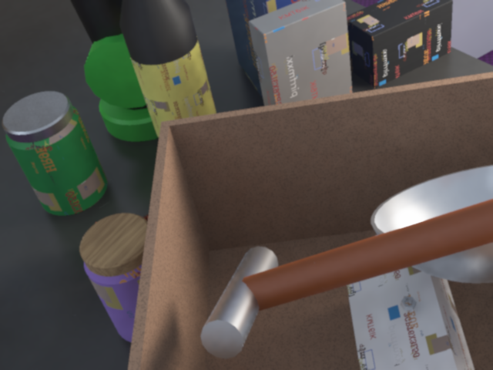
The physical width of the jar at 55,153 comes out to 0.079m.
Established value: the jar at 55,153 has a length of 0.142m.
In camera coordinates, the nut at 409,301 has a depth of 0.483m.
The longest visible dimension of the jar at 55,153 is 0.142m.
